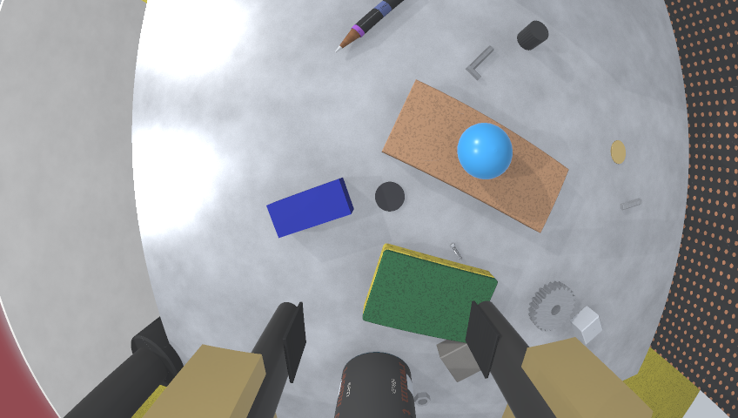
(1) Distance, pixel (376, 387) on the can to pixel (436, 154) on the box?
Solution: 19.9cm
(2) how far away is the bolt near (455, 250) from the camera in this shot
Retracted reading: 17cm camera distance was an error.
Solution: 24.4cm
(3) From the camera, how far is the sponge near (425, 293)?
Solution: 22.9cm
